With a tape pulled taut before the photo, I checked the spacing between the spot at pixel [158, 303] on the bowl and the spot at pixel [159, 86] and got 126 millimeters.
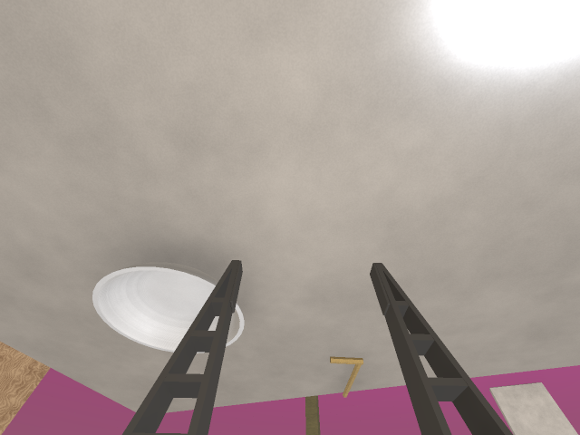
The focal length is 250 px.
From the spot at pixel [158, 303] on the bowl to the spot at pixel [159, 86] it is 126 millimeters.
